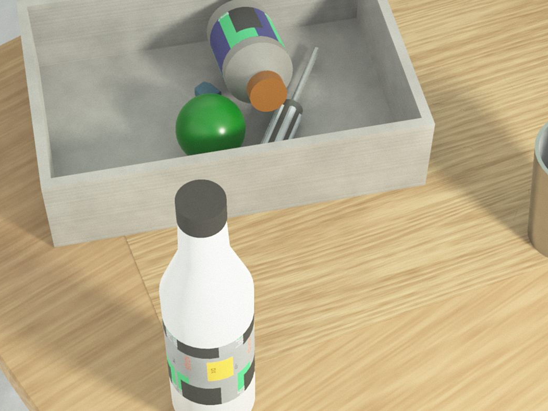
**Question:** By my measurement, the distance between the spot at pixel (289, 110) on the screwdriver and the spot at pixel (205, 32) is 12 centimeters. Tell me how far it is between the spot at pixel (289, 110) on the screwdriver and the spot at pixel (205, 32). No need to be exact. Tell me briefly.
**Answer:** Using the given value, 12 centimeters.

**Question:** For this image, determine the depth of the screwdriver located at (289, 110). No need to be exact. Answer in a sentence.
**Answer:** It's 102 centimeters away.

